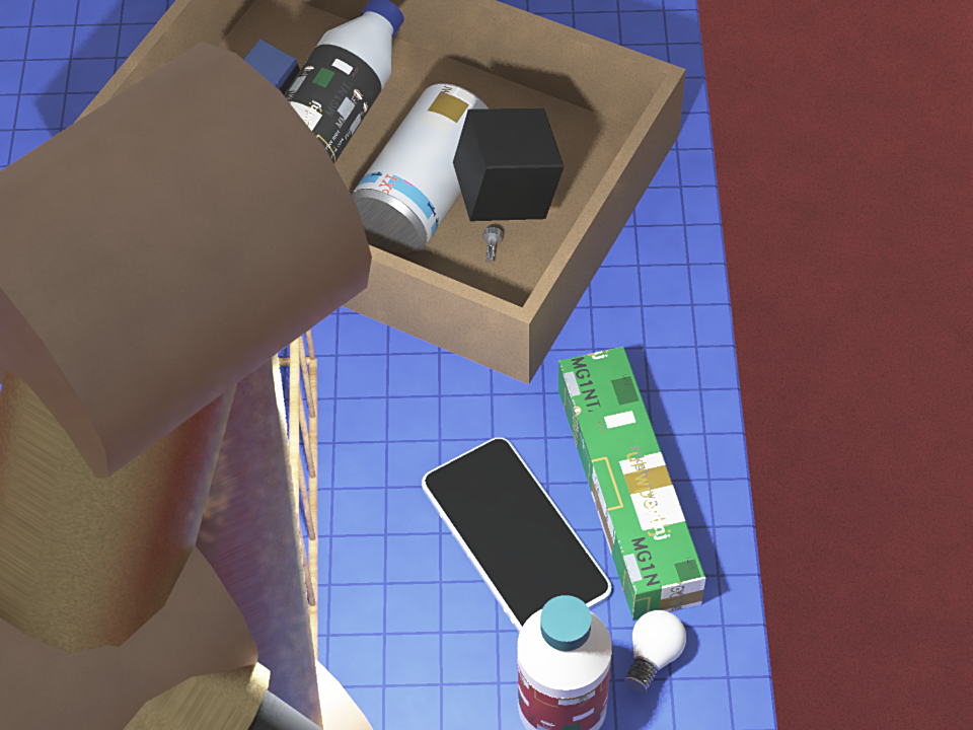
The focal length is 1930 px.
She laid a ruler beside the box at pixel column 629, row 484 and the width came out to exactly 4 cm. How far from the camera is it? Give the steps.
Actual size ~ 4.0 cm (given)
Endpoints: (592, 494), (667, 470)
Size in pixels = sqrt((667 - 592)**2 + (494 - 470)**2) = 79 px
Depth = focal length * actual size / size in pixels = 1930 * 4.0 / 79 = 97.7 cm
